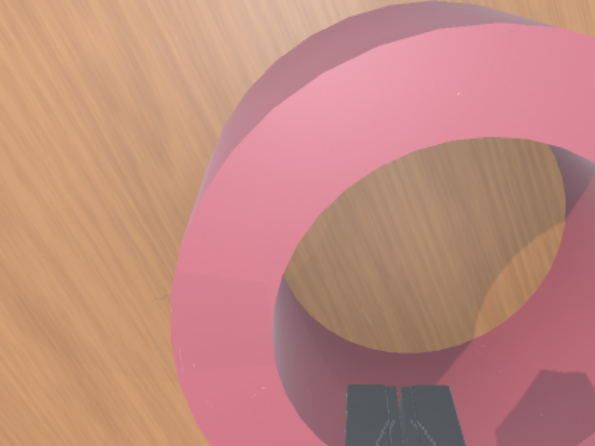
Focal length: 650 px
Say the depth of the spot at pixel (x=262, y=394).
roughly 127 millimetres
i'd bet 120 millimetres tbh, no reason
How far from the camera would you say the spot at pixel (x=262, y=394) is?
roughly 127 millimetres
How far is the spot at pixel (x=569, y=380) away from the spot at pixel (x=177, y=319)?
roughly 90 millimetres
